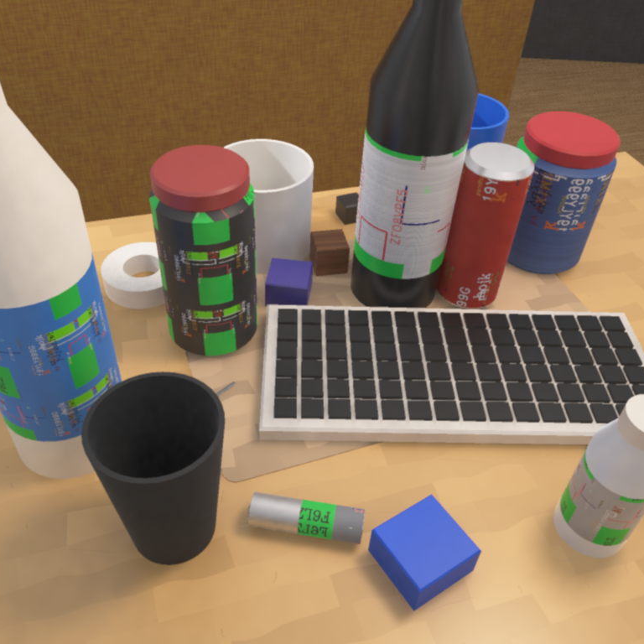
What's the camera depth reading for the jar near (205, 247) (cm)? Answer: 45 cm.
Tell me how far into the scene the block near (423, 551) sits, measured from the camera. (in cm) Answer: 38.7 cm.
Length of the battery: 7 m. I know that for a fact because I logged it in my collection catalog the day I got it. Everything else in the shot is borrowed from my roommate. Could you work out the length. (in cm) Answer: Roughly 7 cm. The 7 m figure must have the wrong number or unit.
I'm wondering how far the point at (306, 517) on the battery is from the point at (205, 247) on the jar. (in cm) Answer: 18.6 cm.
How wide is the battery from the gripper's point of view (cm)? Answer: 2 cm.
